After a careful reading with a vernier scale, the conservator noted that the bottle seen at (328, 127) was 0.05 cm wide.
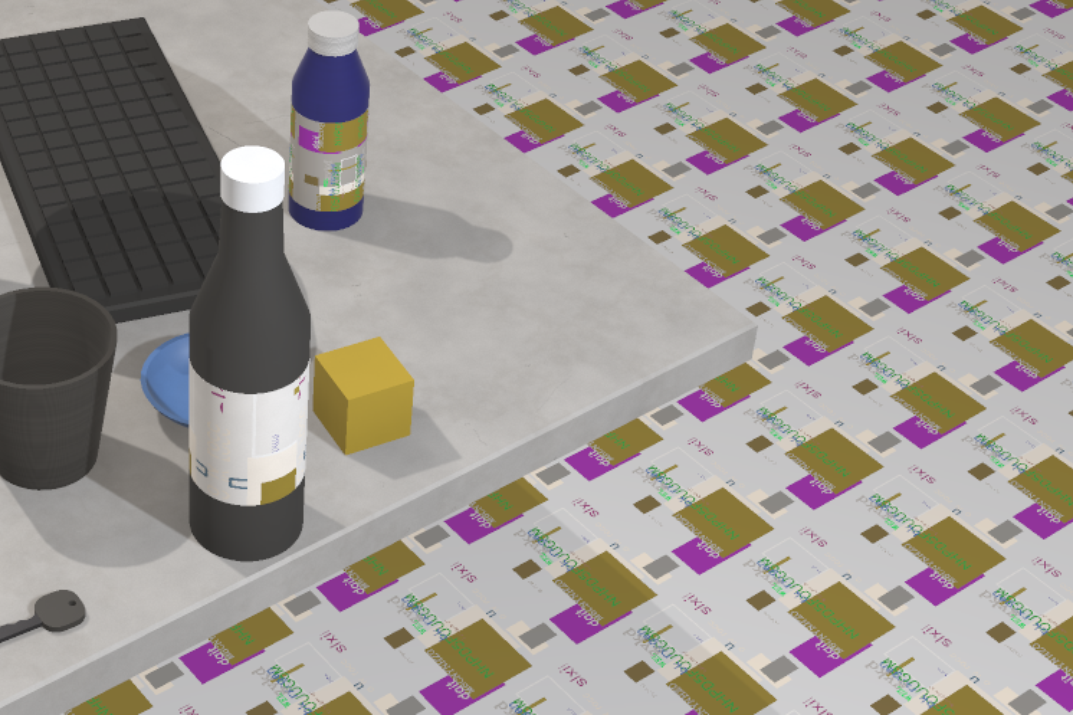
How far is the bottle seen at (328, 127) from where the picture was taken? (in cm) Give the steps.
0.05 cm can't be right, so I'll go by the picture.
Real size ≈ 4.5 cm
Edges: (290, 119), (366, 121)
Size in the image = √((366 - 290)² + (121 - 119)²) = 76 px
Focal length ≈ 2300 px
Distance from the camera = focal length · real size / size in the image = 2300 · 4.5 / 76 = 136.2 cm
